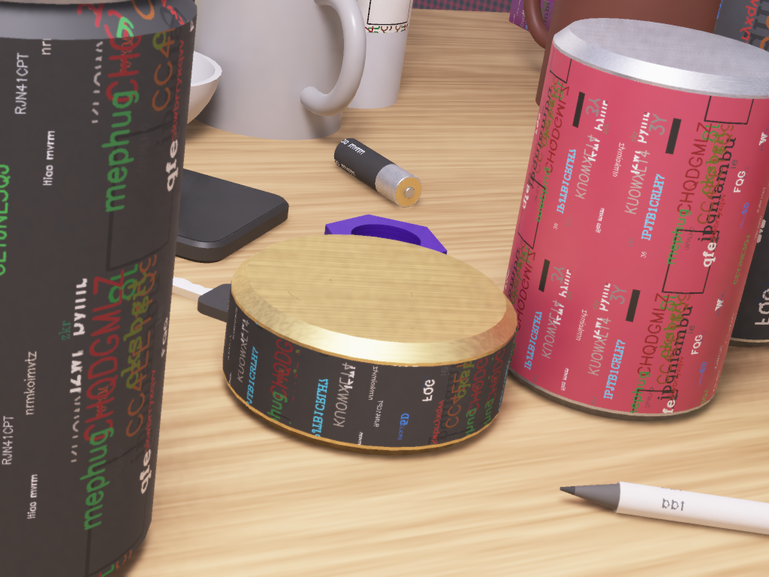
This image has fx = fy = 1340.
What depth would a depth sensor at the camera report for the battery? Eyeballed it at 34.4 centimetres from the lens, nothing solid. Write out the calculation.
Physical span ~ 1.4 cm
Opposite edges: (369, 185), (386, 158)
Span in pixels = sqrt((386 - 369)**2 + (185 - 158)**2) = 32 px
Depth = focal length * physical span / span in pixels = 1340 * 1.4 / 32 = 58.6 cm
